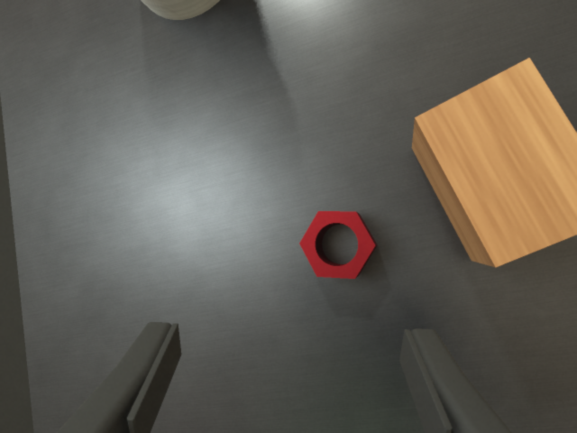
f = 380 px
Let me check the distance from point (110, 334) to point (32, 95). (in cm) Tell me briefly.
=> Point (110, 334) and point (32, 95) are 17.8cm apart.
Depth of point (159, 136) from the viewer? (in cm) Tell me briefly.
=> In camera coordinates, point (159, 136) has a depth of 23.6cm.
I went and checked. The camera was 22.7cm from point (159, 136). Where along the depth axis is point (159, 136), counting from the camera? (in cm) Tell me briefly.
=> Point (159, 136) is at a depth of 22.7cm.
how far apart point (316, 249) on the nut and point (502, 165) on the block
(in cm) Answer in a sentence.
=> In the real scene, point (316, 249) on the nut and point (502, 165) on the block are separated by 8.5cm, point to point.
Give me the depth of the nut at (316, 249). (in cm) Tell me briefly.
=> The camera is separated from the nut at (316, 249) by 18.1cm.
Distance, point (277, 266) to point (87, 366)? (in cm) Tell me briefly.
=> Measured point to point, point (277, 266) and point (87, 366) are 13.7cm apart.
